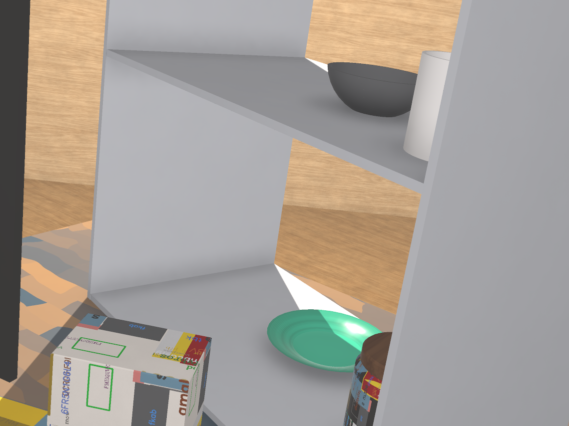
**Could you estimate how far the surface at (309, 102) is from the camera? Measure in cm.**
~75.9 cm

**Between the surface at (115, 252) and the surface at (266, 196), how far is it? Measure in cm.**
~24.1 cm

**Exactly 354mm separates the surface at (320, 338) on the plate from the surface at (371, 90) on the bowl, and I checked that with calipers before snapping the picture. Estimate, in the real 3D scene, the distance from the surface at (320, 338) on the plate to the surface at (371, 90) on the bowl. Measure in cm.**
35.4 cm

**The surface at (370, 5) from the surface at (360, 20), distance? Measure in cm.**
~7.7 cm

